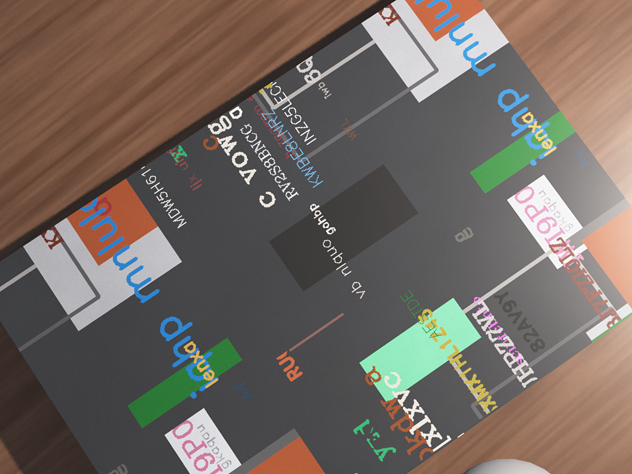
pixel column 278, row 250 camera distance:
19.6 inches
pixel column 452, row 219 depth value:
19.6 inches
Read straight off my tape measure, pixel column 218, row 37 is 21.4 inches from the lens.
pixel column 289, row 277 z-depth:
19.5 inches
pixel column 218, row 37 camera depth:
21.4 inches
